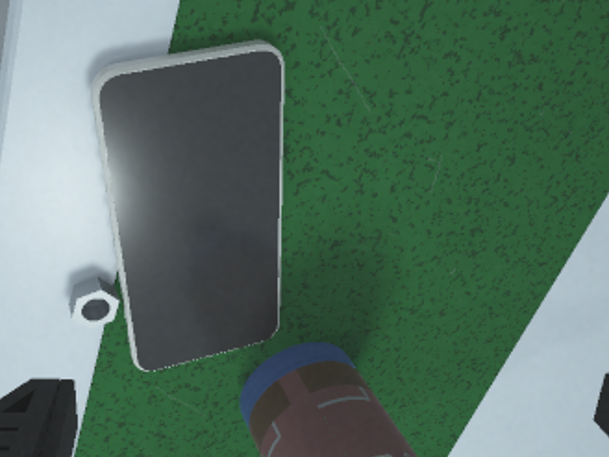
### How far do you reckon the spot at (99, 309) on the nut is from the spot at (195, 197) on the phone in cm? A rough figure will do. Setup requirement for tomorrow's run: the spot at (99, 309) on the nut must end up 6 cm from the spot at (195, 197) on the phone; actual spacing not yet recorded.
7 cm.

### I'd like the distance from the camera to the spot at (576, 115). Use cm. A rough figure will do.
36 cm.

